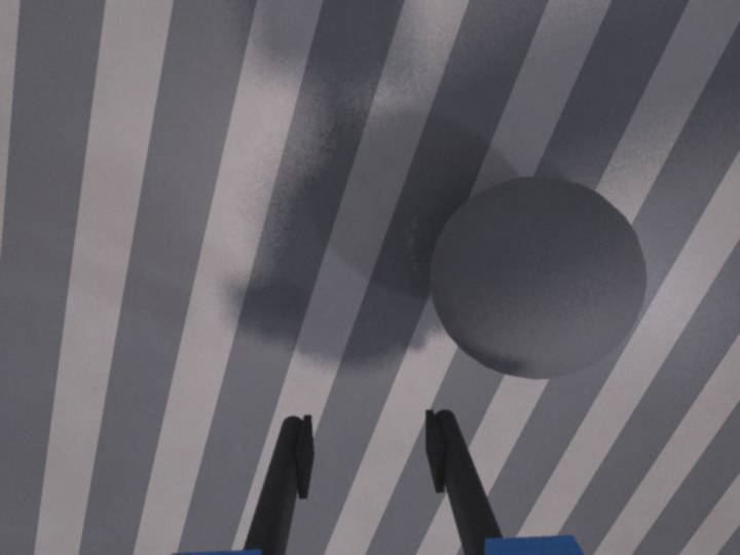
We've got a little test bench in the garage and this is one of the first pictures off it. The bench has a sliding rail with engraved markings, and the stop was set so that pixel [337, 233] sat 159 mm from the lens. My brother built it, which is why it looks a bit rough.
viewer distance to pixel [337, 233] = 159 mm
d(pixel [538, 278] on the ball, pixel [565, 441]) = 124 mm
